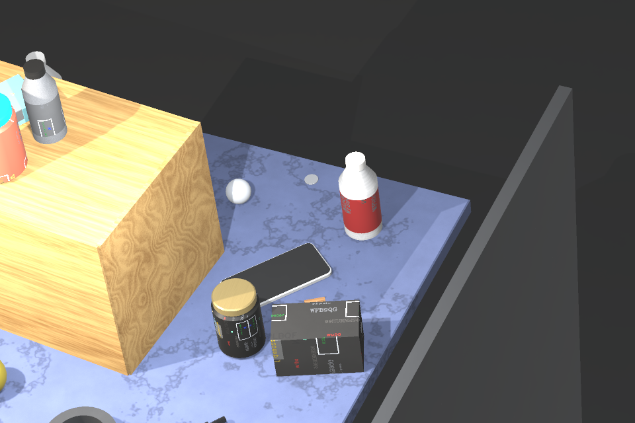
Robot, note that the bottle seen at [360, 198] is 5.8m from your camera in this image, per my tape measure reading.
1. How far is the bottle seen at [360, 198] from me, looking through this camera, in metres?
5.8m
